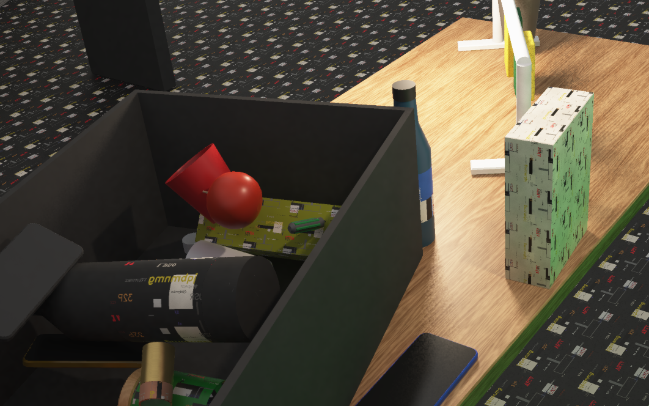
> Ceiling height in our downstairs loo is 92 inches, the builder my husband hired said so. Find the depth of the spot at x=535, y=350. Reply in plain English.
That's 89 inches.
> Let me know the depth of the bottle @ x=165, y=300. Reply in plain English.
The depth is 37 inches.
